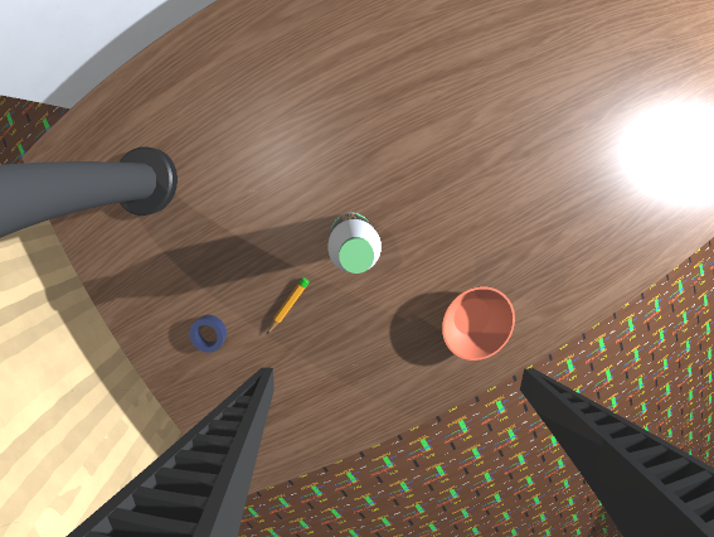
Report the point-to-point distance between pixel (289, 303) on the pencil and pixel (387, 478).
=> roughly 1299 mm
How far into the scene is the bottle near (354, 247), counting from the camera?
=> roughly 340 mm
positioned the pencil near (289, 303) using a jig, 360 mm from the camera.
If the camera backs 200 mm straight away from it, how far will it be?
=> 560 mm
